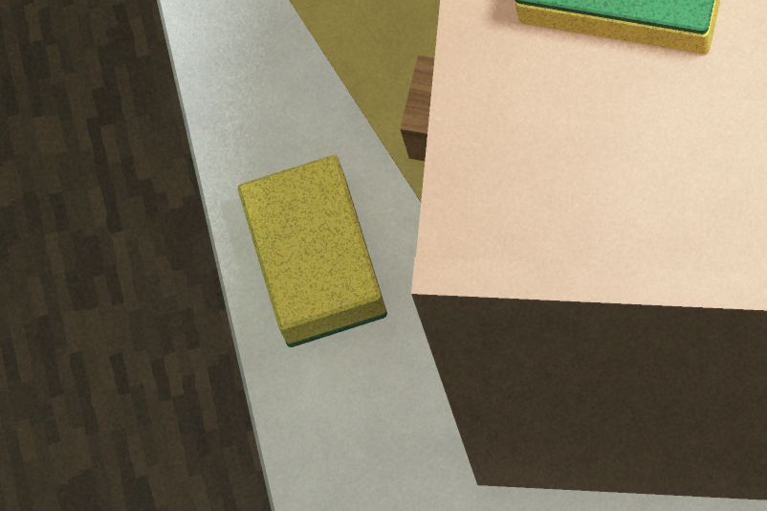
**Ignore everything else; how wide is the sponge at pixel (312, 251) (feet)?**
0.2ft

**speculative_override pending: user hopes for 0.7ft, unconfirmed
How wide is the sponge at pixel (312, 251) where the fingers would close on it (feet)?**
0.2ft

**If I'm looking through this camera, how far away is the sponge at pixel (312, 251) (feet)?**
6ft

